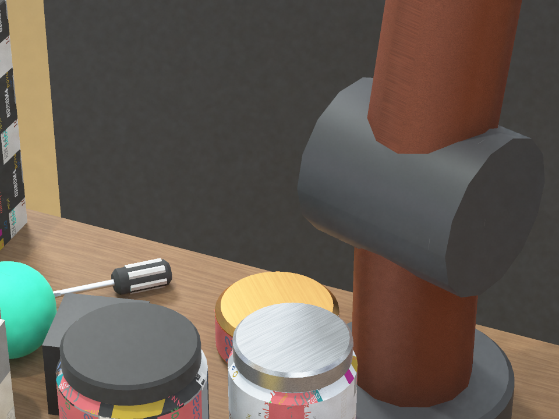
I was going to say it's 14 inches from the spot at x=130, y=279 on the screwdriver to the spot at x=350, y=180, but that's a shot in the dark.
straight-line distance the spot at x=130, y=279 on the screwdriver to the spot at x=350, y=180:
11 inches
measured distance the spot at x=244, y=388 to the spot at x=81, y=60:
26 inches
